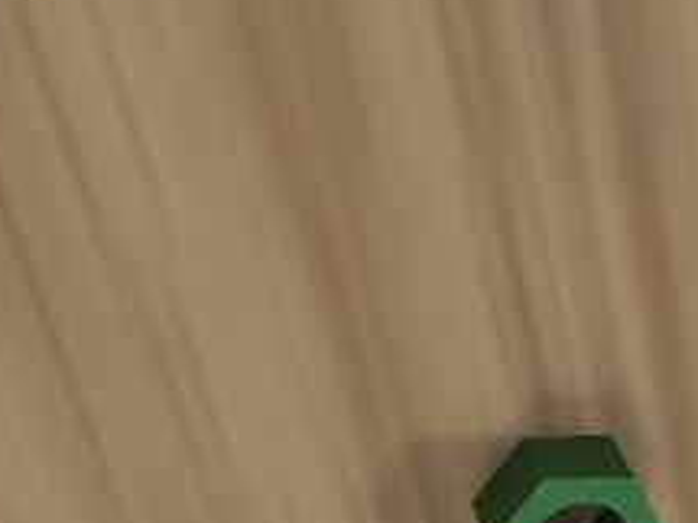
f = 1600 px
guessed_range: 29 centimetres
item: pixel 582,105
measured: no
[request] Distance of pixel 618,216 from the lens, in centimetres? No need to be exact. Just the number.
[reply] 16
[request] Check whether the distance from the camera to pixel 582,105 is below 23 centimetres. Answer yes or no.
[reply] Yes.
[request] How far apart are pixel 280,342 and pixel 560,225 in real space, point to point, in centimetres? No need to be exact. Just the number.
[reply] 3
